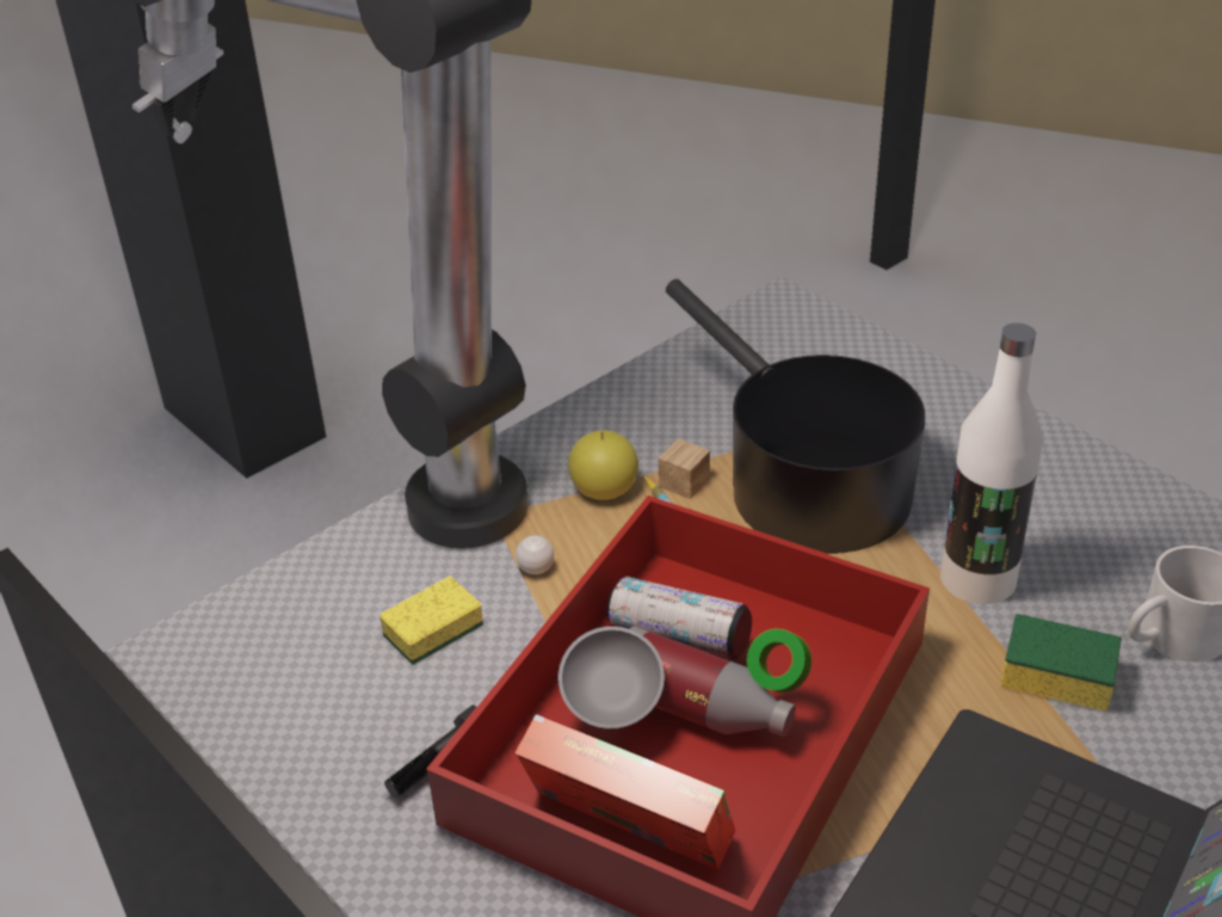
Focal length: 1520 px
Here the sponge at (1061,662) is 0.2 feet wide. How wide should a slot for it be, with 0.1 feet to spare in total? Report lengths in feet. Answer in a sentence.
Going by the figure you gave, it's 0.3 feet.
